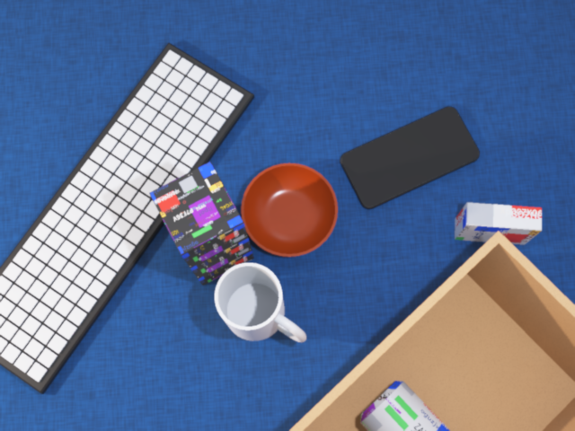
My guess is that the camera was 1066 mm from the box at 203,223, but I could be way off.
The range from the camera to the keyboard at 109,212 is 987 mm.
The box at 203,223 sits 812 mm from the camera.
